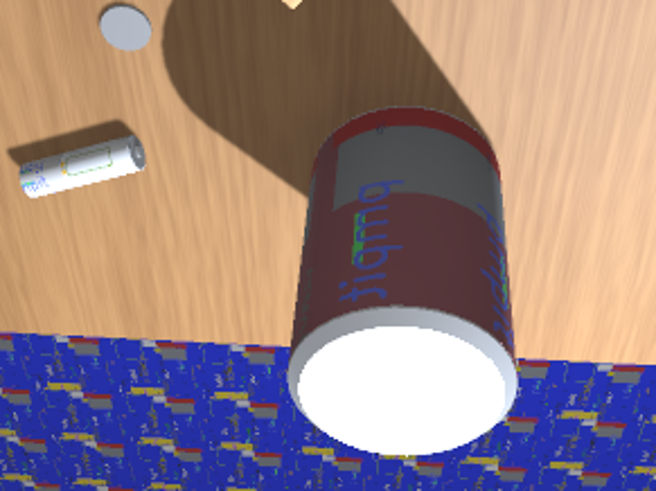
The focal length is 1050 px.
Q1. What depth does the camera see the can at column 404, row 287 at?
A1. 32 cm

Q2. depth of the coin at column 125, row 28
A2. 37.4 cm

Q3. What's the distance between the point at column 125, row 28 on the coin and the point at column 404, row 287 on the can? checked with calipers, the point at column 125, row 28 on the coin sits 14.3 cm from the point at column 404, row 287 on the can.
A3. 14.3 cm

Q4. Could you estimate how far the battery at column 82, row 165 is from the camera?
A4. 40.6 cm

